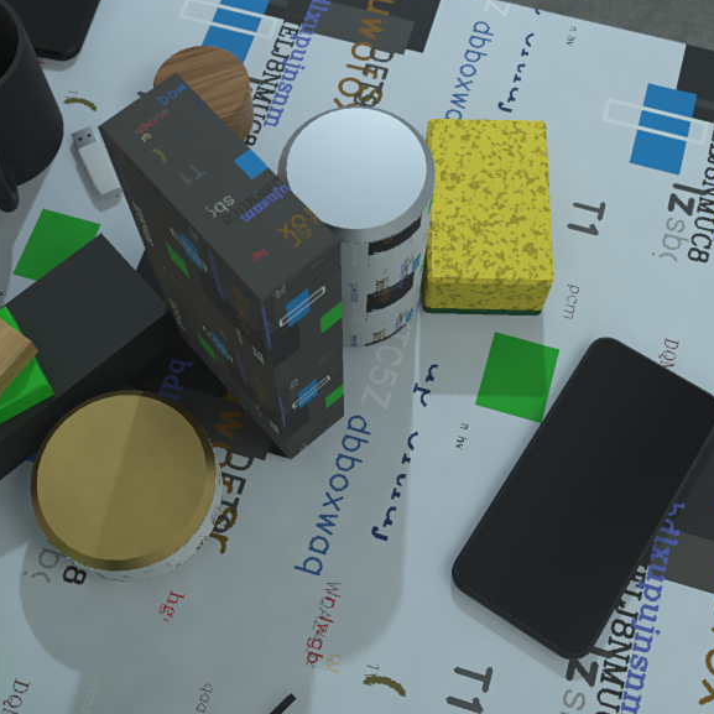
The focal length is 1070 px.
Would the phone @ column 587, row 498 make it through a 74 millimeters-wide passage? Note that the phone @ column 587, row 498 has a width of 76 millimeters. No
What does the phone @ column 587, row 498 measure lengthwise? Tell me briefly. 158 millimeters.
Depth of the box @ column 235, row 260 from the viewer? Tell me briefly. The depth is 378 millimeters.
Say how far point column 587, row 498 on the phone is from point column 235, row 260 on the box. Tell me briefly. 253 millimeters
